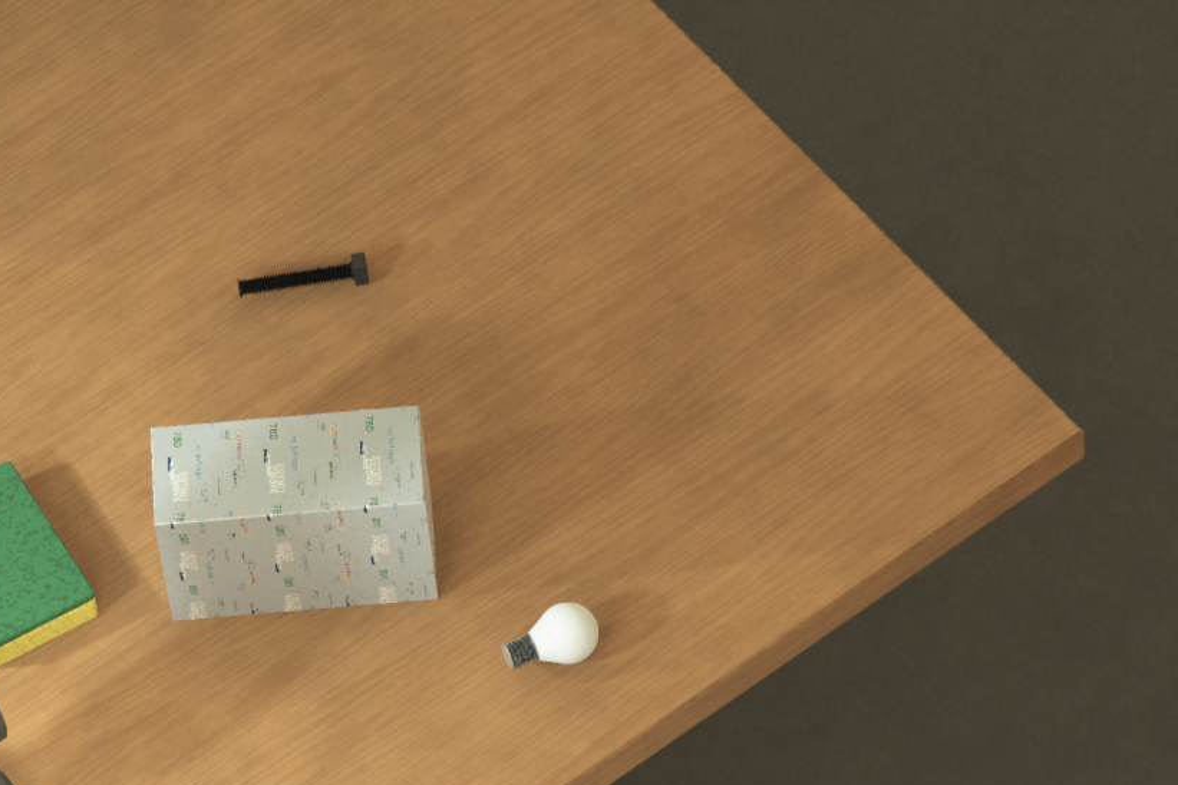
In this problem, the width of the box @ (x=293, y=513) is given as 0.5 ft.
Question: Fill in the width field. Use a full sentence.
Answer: The box @ (x=293, y=513) measures 0.5 ft across.

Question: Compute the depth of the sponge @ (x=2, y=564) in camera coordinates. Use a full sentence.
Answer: The sponge @ (x=2, y=564) has a depth from the camera of 12.7 ft.

